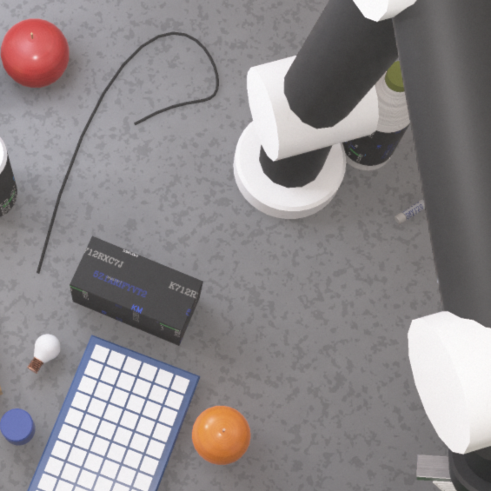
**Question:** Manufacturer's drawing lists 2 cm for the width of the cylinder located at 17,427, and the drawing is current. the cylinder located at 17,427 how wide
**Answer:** 2 cm

